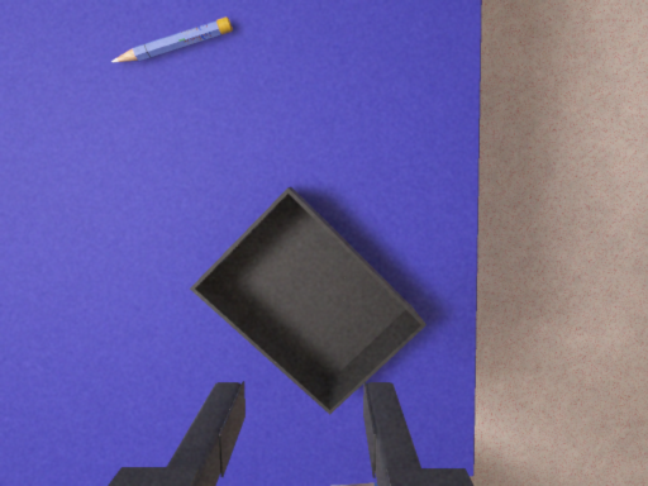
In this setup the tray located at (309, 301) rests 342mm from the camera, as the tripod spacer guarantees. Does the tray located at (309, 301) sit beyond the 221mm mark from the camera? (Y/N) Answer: Y
